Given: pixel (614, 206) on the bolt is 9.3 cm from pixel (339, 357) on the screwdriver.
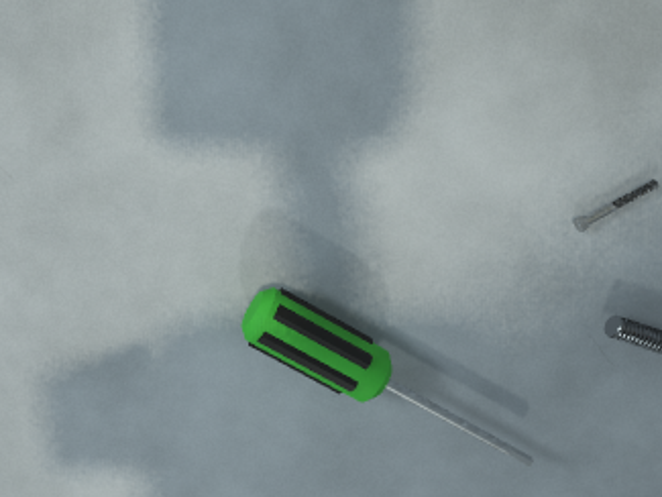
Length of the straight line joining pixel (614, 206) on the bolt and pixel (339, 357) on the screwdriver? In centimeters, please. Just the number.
9.3
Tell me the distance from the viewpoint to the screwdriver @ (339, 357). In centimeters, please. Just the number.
18.8
